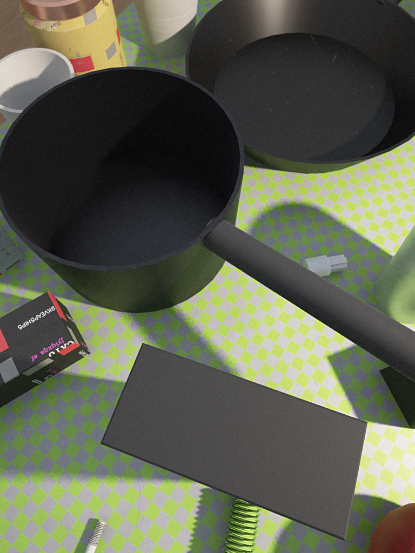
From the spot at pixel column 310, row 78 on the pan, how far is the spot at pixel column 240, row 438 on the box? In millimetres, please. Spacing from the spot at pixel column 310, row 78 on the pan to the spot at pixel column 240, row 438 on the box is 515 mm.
Measured in 3D, the distance from the spot at pixel column 310, row 78 on the pan to the spot at pixel column 240, row 438 on the box is 515 mm.
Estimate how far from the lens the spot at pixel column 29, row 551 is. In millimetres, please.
The distance from the camera to the spot at pixel column 29, row 551 is 342 mm.
